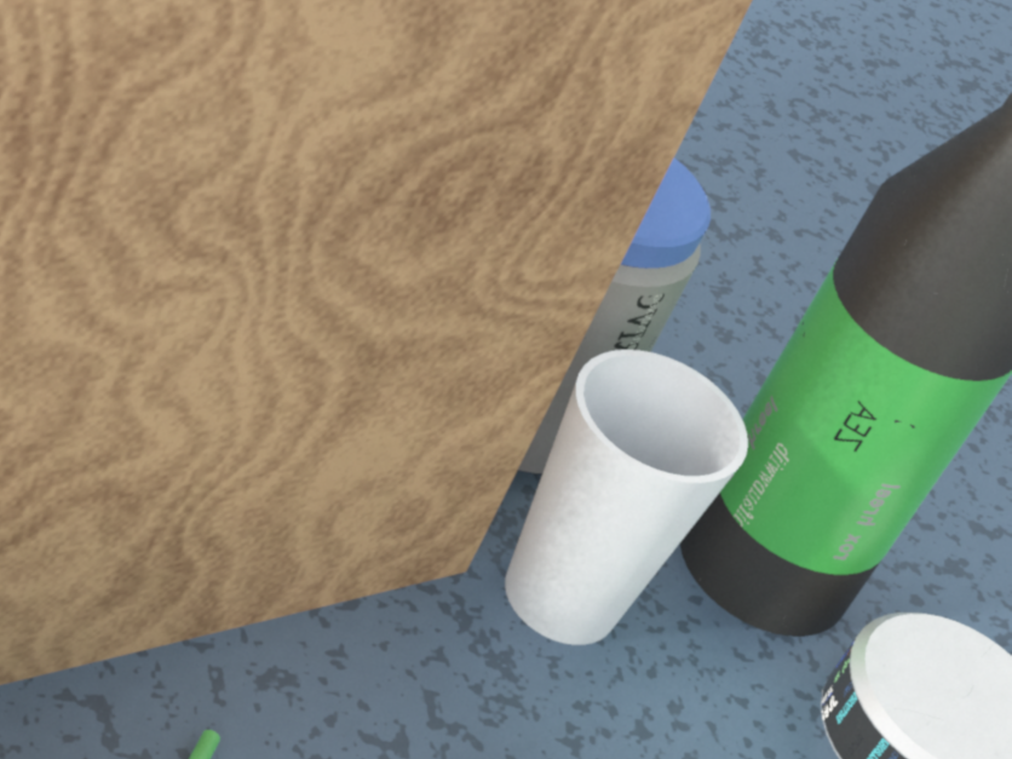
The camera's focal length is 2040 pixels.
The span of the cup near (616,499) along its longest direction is 11.8 cm.
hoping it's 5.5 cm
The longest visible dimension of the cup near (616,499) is 11.8 cm.
